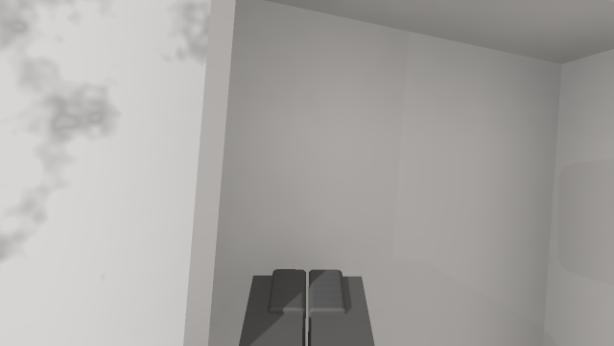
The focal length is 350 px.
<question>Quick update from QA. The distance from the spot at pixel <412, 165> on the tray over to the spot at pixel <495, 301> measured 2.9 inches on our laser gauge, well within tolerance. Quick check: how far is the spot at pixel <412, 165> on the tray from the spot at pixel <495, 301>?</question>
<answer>The vector from the spot at pixel <412, 165> on the tray to the spot at pixel <495, 301> has a length of 2.9 inches.</answer>
